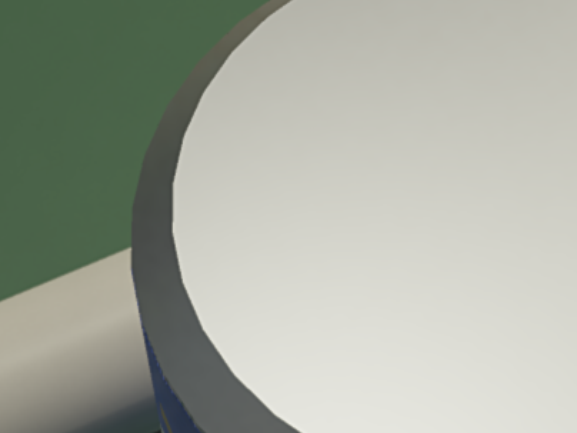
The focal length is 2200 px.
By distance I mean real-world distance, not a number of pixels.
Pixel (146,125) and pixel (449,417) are 175 millimeters apart.
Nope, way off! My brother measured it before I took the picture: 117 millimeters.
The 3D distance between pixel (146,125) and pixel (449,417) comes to 117 millimeters.
